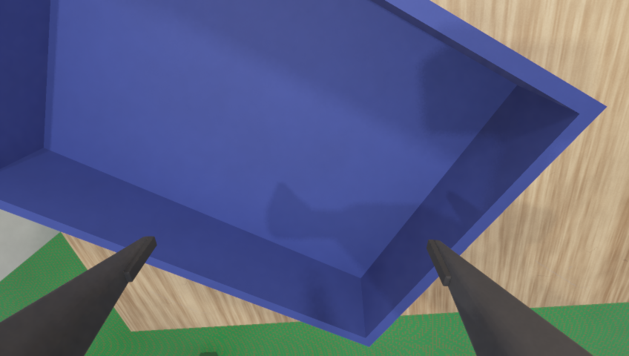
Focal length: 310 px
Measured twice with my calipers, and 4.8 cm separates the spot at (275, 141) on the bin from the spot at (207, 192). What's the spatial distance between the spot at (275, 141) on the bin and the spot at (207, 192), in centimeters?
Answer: I'll go with the given 4.8 cm.
